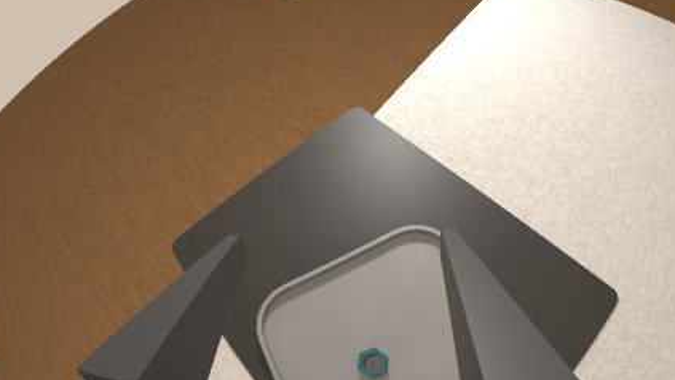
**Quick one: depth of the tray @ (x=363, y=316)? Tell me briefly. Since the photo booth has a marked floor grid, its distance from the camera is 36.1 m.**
That 36.1 m doesn't fit this picture. I'd estimate 36.1 centimetres.

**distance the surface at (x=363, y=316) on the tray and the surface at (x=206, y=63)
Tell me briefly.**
approx 244.4 centimetres

